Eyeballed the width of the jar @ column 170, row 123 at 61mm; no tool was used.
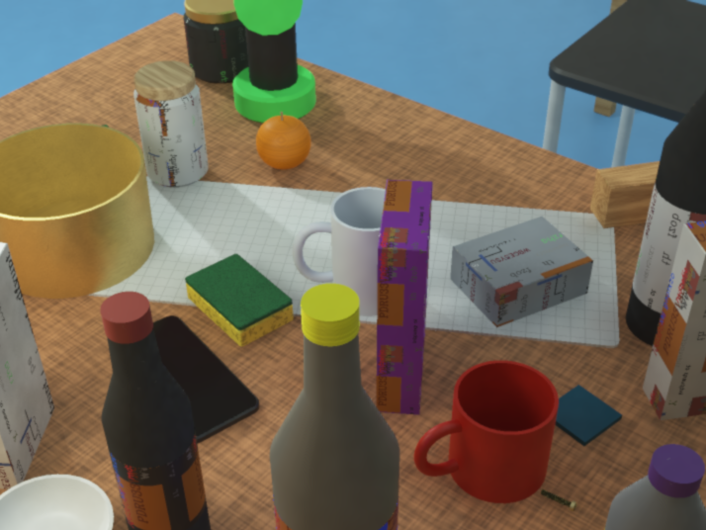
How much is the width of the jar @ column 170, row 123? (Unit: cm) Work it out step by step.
Distance from the camera ≈ 109.0 cm
Edge pixels: (139, 129), (201, 118)
Span in the image = sqrt((201 - 139)^2 + (129 - 118)^2) = 63 px
Focal length ≈ 1030 px
True span = distance from the camera * span in the image / focal length = 109.0 * 63 / 1030 = 6.7 cm
